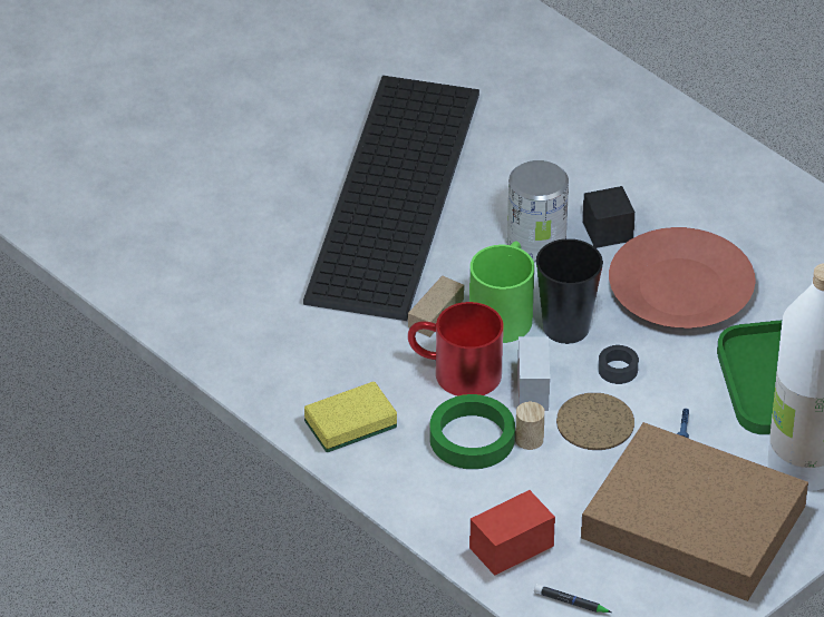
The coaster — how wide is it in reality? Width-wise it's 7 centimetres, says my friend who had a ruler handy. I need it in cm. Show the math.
Actual size = 7.0 cm (your figure)
So the width is 7.0 cm.
